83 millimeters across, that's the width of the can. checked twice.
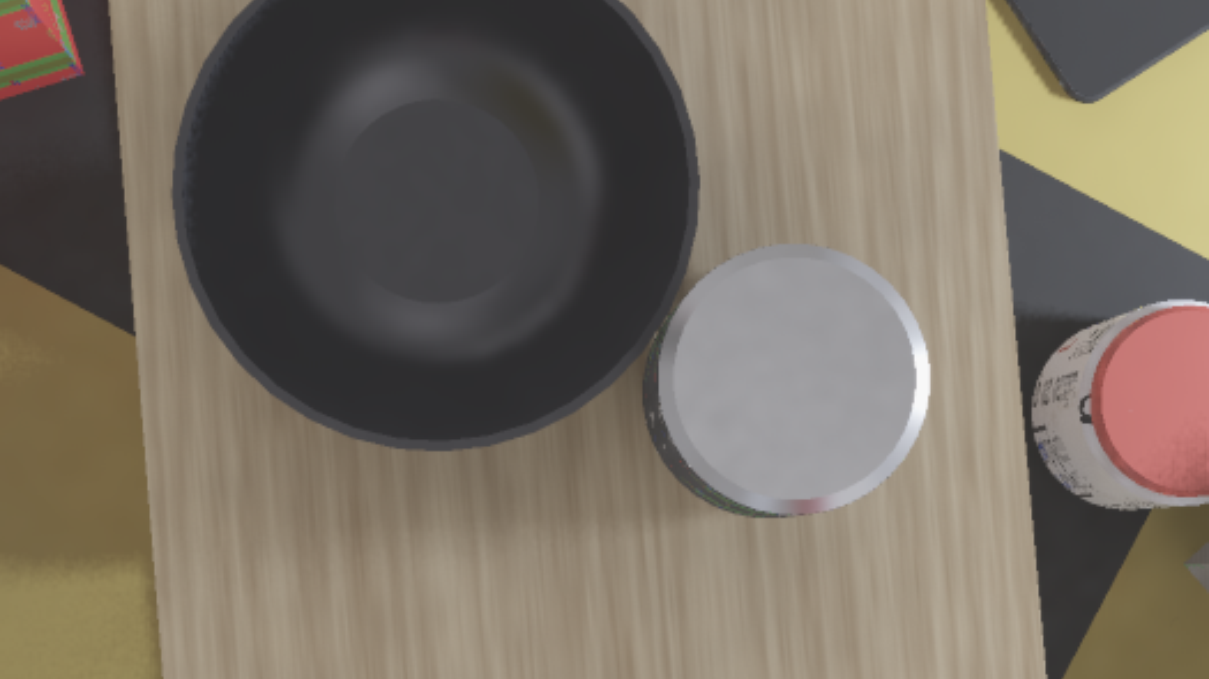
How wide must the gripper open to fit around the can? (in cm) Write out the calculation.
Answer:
Actual span: about 8.3 cm (given)
Answer: 8.3 cm
